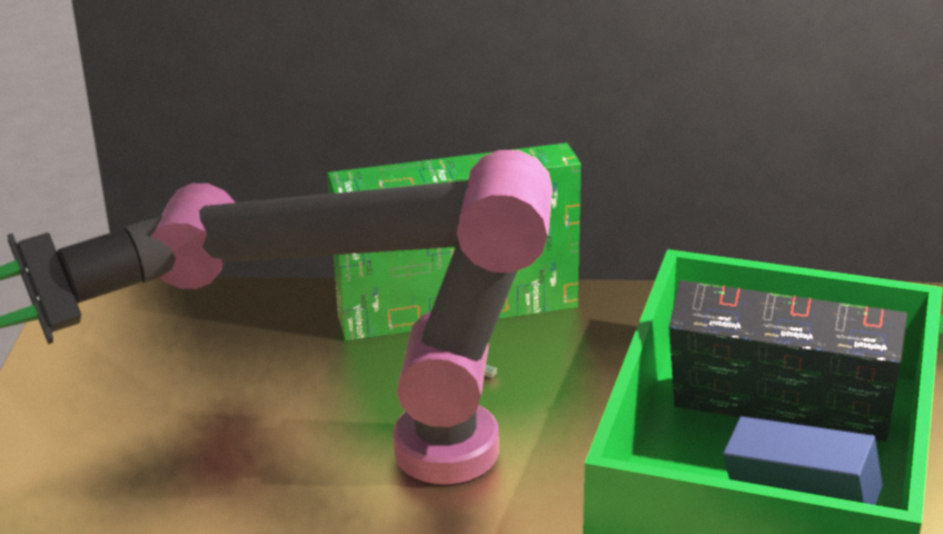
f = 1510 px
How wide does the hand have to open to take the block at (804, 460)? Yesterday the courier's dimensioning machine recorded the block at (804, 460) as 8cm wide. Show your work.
Actual size = 8.0 cm (given)
So the width is 8.0 cm.
